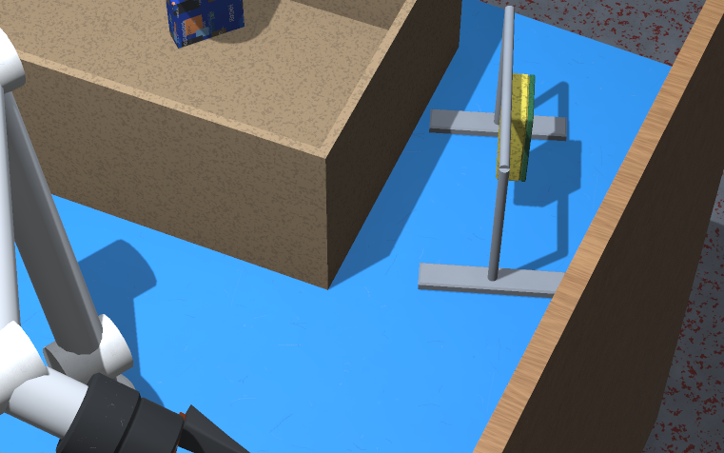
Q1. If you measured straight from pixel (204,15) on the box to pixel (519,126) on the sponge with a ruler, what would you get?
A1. 0.46 metres

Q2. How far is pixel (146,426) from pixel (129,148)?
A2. 0.52 metres

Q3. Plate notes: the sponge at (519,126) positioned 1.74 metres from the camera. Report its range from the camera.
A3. 1.74 metres

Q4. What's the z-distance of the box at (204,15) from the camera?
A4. 1.99 metres

